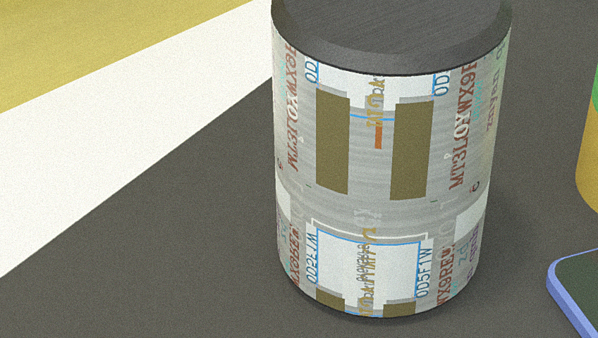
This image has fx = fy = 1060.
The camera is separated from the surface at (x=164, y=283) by 15 inches.
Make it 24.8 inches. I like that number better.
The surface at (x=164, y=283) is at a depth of 15 inches.
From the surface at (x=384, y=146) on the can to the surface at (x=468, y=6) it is 1.9 inches.
